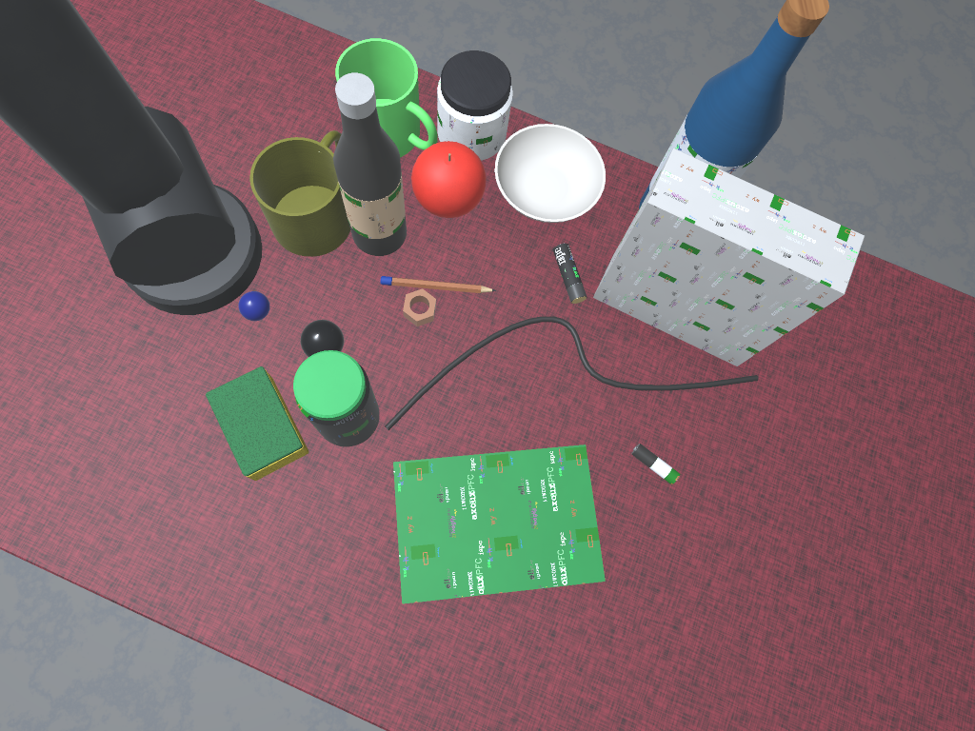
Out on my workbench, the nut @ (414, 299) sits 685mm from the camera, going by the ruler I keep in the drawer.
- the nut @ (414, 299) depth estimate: 685mm
